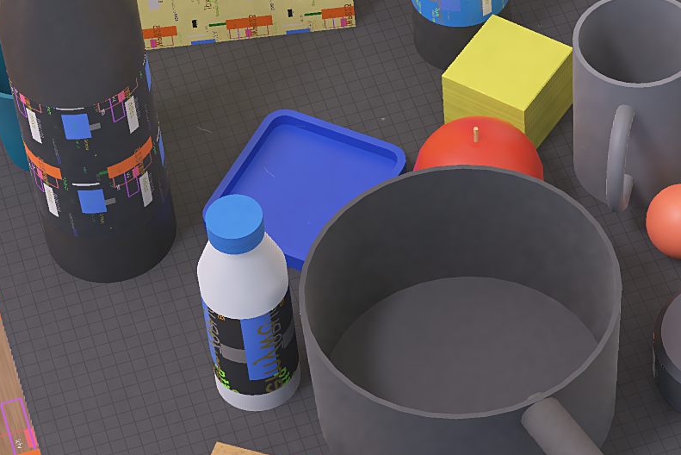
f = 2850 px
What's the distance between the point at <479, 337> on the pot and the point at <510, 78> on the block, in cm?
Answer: 16 cm
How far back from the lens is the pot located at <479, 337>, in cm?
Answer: 159 cm
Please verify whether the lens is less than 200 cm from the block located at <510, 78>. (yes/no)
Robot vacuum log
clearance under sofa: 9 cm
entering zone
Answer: yes
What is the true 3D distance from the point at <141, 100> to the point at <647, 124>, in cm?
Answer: 28 cm
